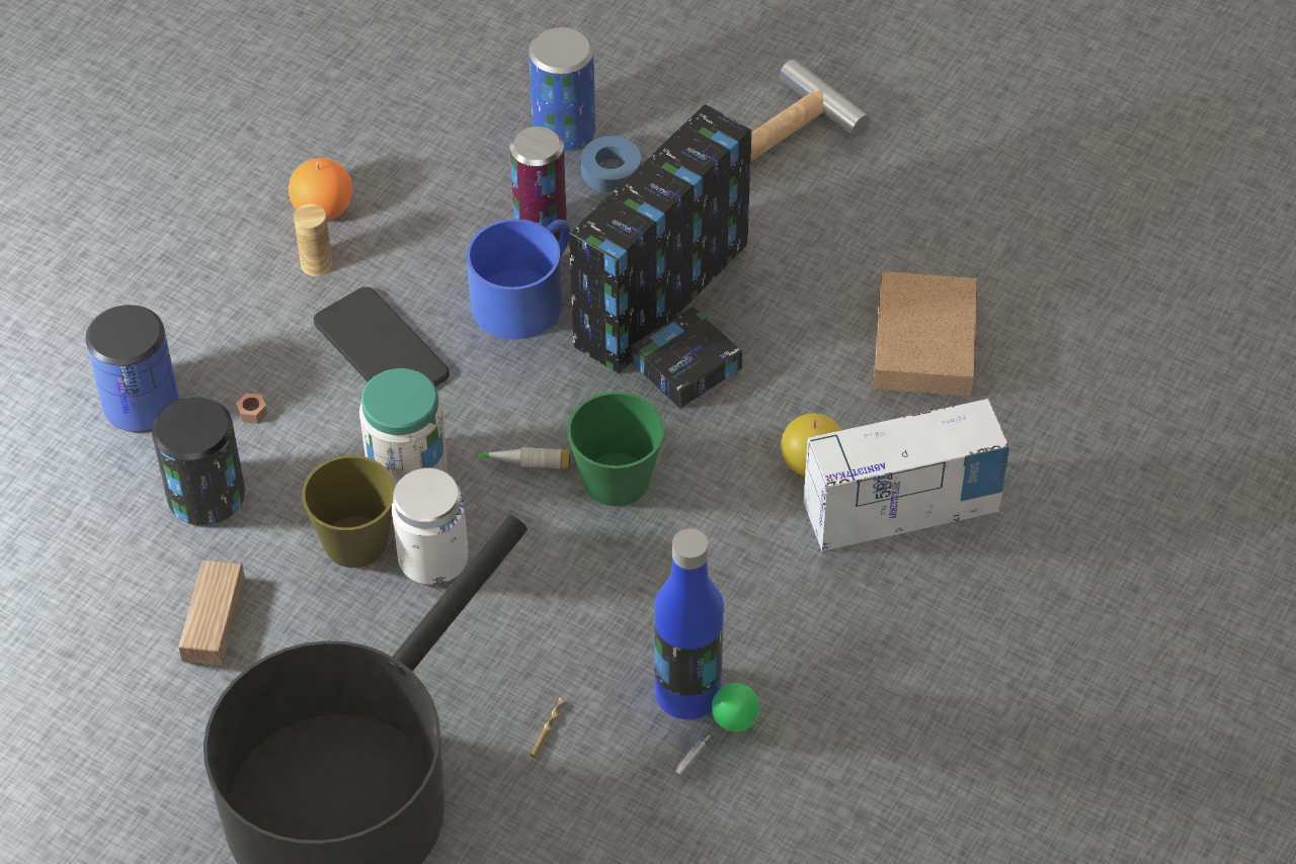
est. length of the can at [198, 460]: 12 cm
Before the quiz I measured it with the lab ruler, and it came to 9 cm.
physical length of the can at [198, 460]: 9 cm
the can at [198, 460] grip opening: 5 cm
